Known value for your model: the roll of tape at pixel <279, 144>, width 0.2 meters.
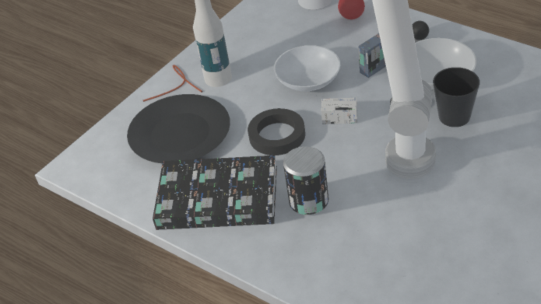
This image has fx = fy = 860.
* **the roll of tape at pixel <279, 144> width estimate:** 0.2 meters
